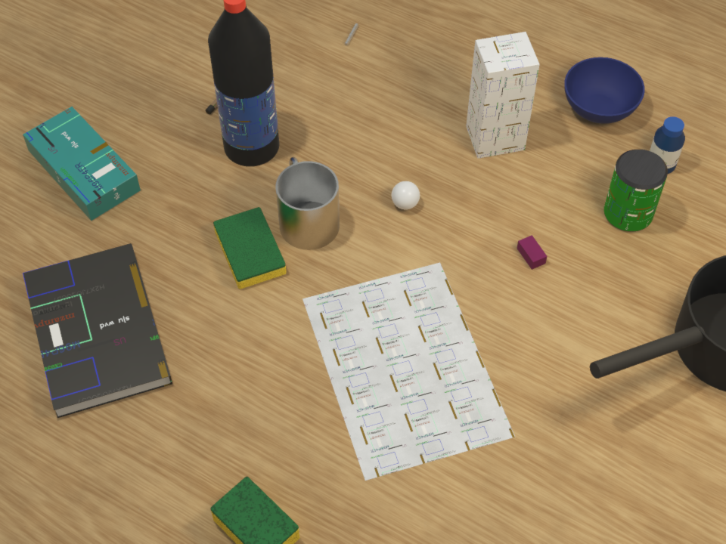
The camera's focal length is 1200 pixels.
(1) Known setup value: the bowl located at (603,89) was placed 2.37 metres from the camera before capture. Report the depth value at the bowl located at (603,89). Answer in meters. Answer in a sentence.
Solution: You said it's 2.37 metres.
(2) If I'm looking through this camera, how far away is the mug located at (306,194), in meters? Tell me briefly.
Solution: Depth: 2.2 metres.
